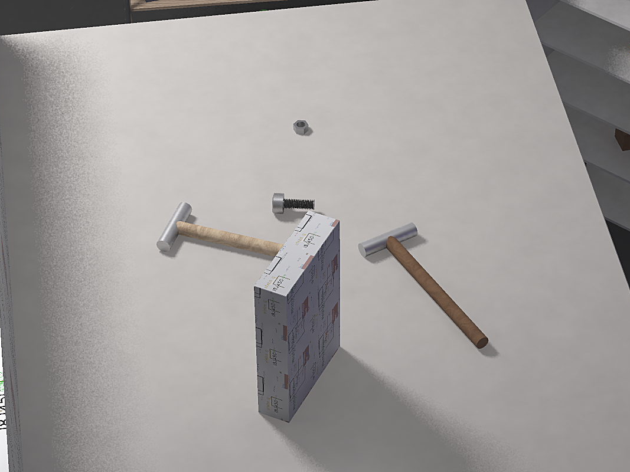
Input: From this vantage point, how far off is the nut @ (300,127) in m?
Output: 4.36 metres
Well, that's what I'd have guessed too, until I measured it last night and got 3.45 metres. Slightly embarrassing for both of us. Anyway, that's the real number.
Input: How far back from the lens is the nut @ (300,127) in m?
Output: 3.45 metres
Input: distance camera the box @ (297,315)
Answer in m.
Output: 2.9 metres
